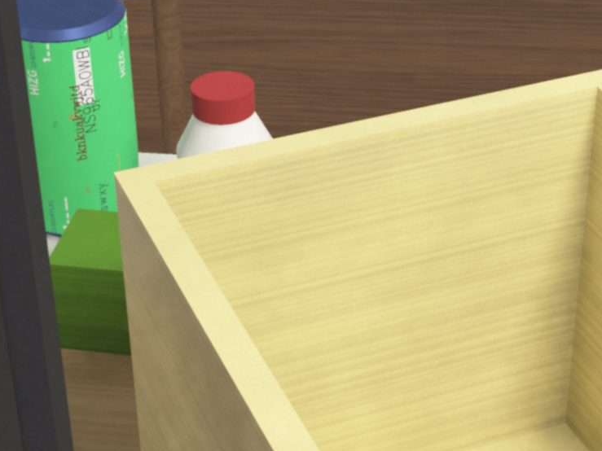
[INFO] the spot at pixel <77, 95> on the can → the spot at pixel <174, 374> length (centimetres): 29
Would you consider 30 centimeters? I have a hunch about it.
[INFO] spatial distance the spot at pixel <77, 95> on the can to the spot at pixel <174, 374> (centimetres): 29
